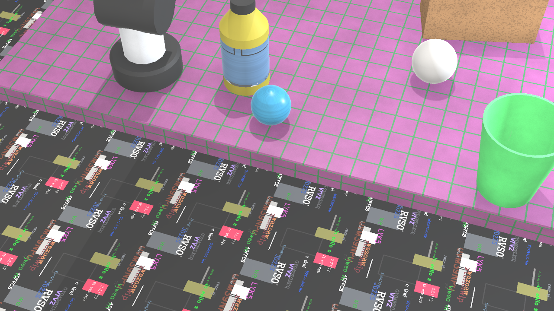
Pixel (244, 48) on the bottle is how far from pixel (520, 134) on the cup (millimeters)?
approximately 332 mm
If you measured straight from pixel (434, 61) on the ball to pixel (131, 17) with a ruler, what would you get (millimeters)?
approximately 371 mm
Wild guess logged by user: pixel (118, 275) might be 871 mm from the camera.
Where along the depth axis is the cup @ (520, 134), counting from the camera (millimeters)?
approximately 813 mm
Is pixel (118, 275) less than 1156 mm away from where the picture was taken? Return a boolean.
false
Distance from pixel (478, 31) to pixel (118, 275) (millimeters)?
approximately 883 mm
